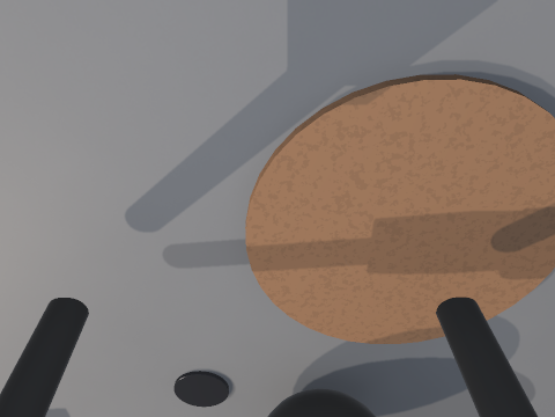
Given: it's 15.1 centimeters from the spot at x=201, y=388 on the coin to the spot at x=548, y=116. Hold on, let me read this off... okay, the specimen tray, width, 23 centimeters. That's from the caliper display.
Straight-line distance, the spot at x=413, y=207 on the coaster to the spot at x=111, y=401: 14.9 centimeters.
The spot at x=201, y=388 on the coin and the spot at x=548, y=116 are 15.1 centimeters apart.
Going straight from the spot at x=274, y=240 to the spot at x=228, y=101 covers 4.4 centimeters.
